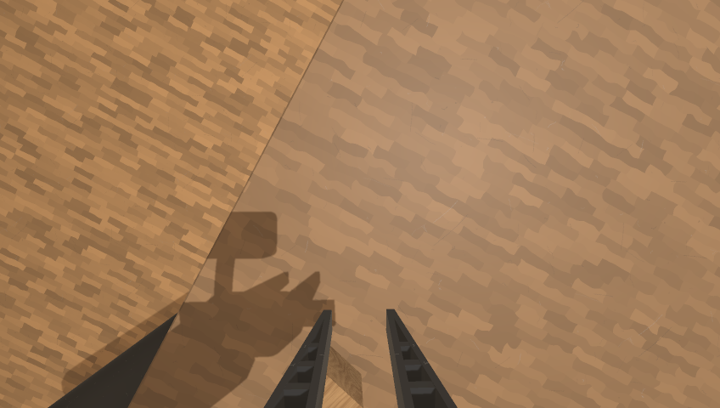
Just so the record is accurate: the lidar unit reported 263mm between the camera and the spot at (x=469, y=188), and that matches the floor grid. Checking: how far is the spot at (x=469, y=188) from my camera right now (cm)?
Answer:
26.3 cm
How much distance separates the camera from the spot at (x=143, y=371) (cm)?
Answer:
roughly 44.7 cm
